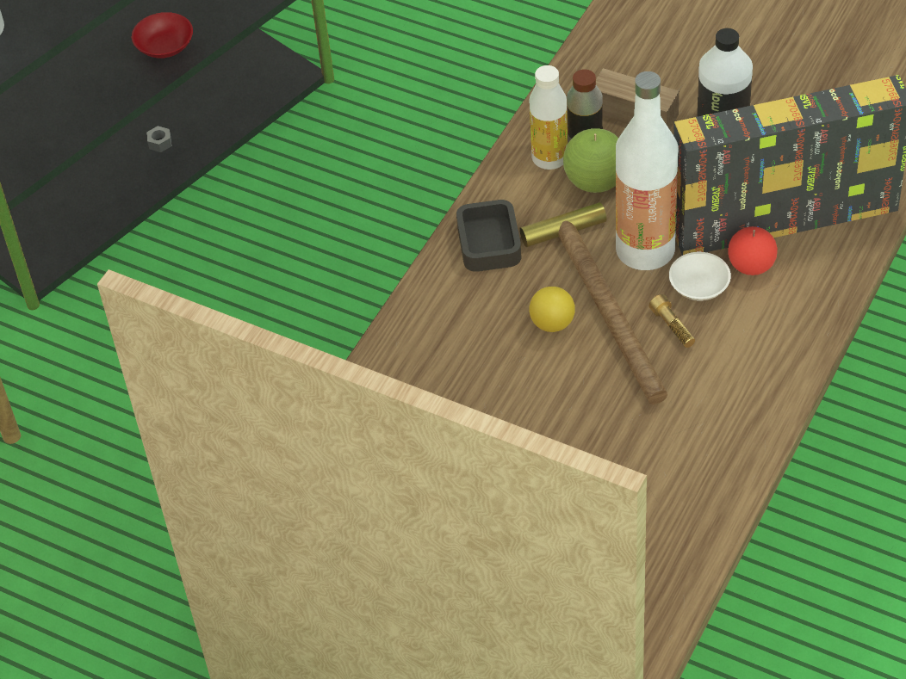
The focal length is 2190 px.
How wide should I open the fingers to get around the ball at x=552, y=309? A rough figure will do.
around 5 centimeters

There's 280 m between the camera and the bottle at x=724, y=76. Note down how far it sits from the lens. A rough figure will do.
I think there's been a mix-up: it looks like 282 centimeters, not 280 m.

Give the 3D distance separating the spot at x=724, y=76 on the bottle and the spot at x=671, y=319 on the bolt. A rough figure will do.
around 34 centimeters

